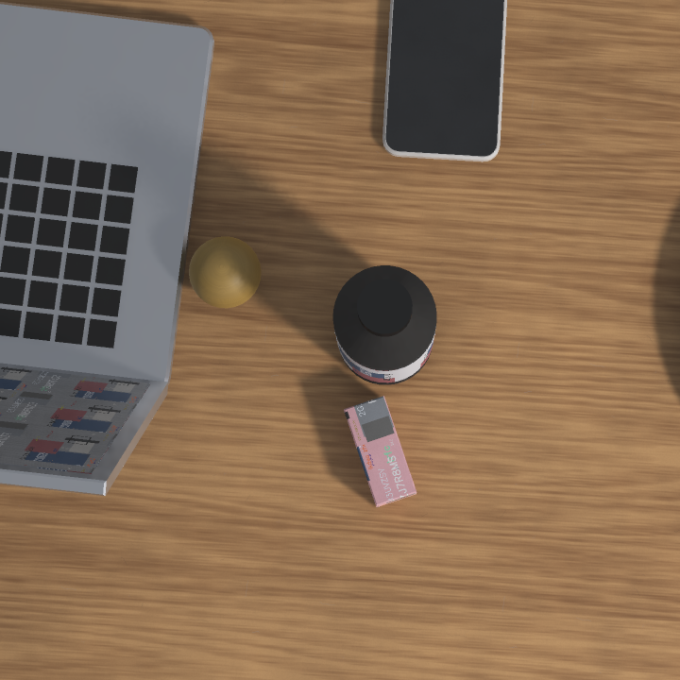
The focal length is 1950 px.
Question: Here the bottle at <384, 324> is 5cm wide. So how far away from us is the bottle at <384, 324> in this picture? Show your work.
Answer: True span ≈ 5.0 cm, as given
Endpoints: (333, 325), (435, 325)
Apparent span = 435 - 333 = 102 px
Distance = focal length * true span / apparent span = 1950 * 5.0 / 102 = 95.6 cm
